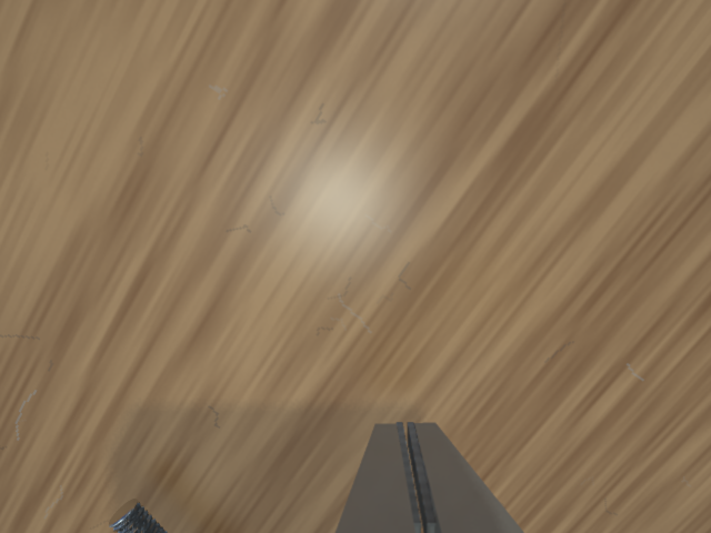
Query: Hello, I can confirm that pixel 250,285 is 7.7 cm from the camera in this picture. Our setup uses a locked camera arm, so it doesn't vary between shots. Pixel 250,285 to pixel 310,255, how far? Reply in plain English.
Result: It comes to 1.1 cm.
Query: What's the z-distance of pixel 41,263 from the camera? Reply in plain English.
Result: It's 7.6 cm away.
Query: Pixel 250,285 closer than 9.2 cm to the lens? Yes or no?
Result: Yes
